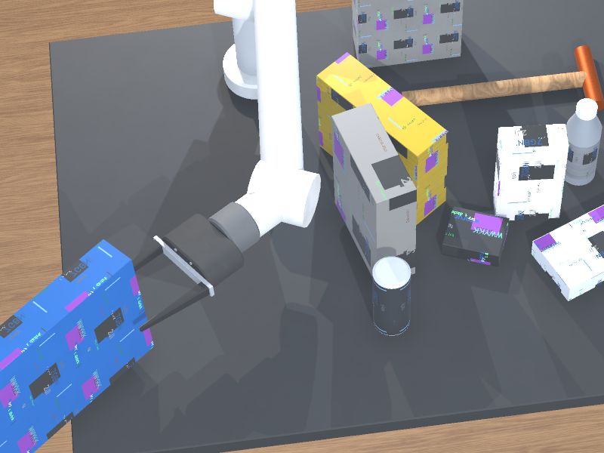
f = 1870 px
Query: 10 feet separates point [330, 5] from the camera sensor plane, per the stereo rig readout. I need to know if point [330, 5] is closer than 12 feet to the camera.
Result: yes
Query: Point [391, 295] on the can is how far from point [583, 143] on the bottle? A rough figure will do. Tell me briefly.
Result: I get 1 foot.
